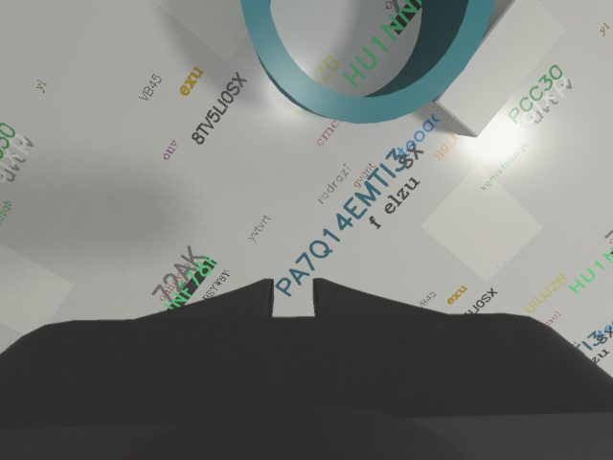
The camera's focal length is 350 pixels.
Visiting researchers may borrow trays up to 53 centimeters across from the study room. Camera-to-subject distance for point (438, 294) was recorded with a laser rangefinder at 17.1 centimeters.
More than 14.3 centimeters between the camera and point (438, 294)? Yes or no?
Yes.

